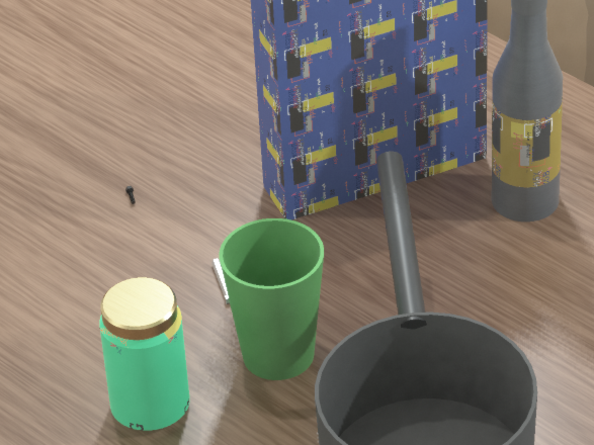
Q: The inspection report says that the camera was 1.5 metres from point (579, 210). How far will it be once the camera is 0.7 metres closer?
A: 0.8 metres
